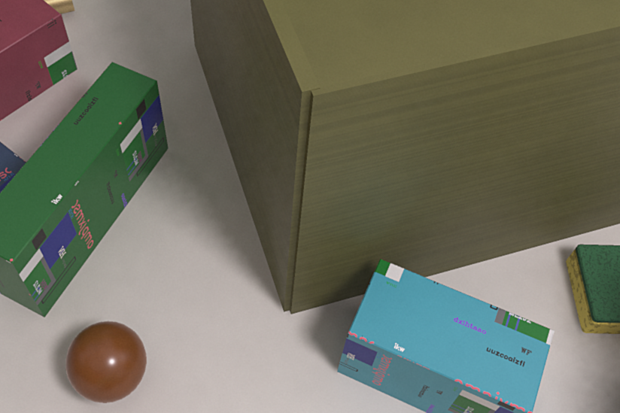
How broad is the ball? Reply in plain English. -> Roughly 5.4 cm.
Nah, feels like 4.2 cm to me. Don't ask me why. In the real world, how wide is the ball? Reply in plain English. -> Looks like 5.4 cm.
